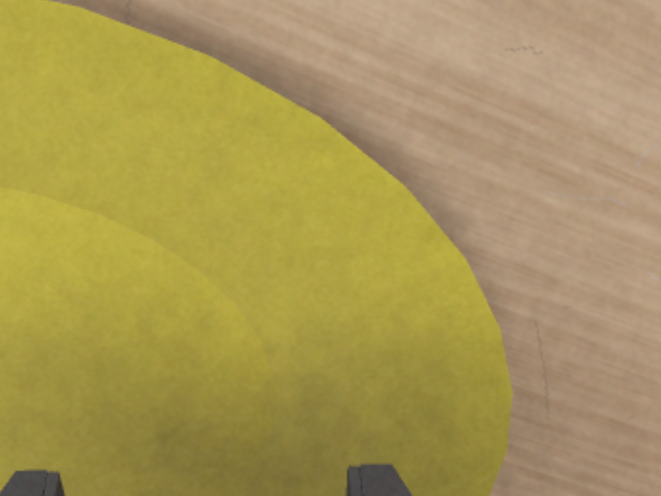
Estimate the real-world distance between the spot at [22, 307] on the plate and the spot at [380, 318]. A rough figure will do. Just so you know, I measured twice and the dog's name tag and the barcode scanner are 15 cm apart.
about 7 cm
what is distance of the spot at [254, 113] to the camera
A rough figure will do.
about 15 cm
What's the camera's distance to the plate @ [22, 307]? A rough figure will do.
about 20 cm
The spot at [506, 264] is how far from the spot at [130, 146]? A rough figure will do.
about 8 cm
